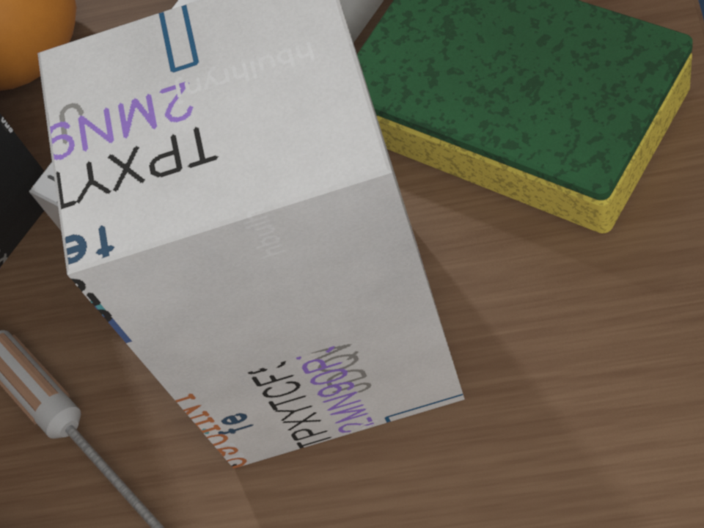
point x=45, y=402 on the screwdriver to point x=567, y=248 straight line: 0.172 metres
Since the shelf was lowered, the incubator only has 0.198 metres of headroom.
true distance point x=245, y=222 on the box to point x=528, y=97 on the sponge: 0.153 metres
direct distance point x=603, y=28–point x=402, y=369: 0.133 metres
